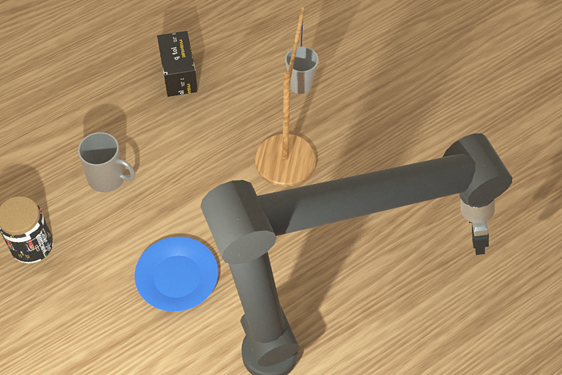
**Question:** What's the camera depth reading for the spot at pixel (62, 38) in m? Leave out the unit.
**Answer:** 2.17

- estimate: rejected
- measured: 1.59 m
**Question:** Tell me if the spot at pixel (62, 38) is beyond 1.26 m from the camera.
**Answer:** yes

